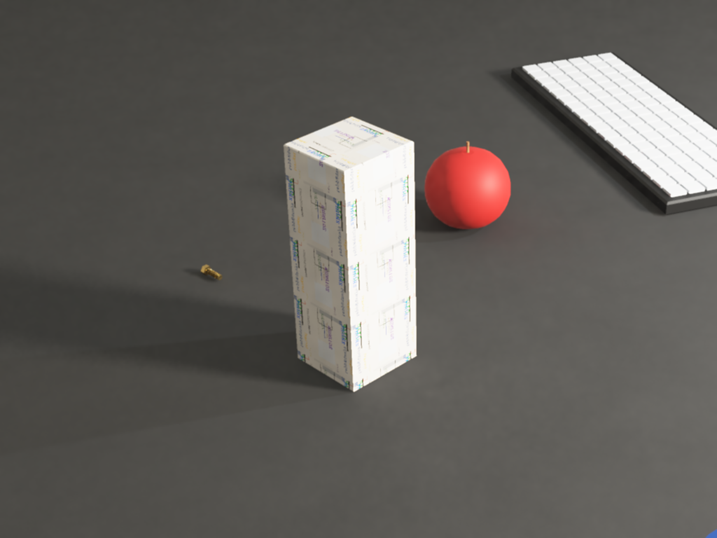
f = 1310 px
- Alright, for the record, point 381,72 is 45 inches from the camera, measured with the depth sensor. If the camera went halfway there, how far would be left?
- 22.5 inches
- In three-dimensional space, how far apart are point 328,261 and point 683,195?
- 12.4 inches
